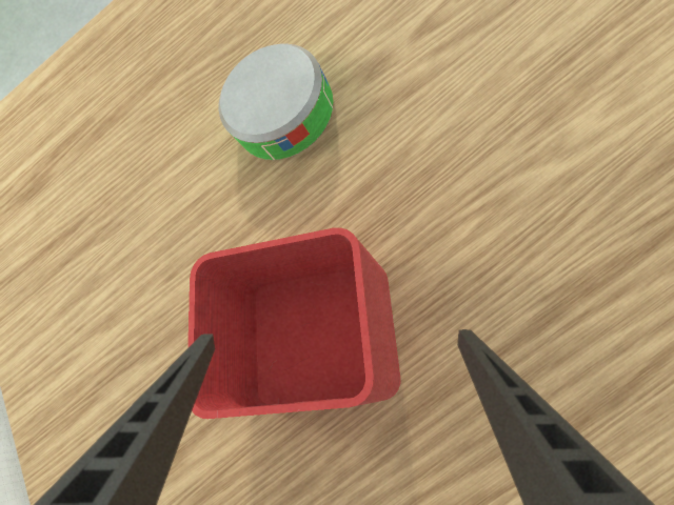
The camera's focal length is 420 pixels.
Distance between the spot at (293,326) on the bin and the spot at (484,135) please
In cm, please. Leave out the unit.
18.4
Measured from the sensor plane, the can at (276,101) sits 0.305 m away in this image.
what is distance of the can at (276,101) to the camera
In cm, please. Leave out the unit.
30.5
